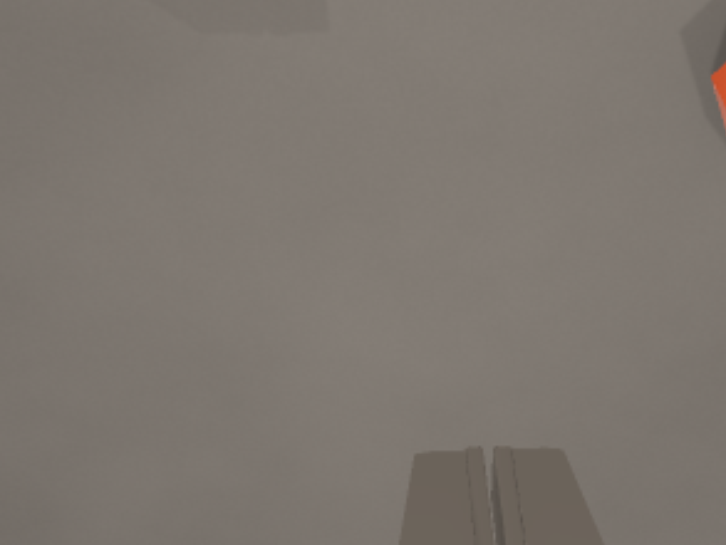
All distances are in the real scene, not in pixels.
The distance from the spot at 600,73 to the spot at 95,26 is 7.1 cm.
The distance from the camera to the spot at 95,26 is 14.9 cm.
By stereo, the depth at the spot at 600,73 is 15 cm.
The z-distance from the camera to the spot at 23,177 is 16.3 cm.
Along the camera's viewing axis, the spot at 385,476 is 20.5 cm out.
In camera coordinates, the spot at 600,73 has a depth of 15 cm.
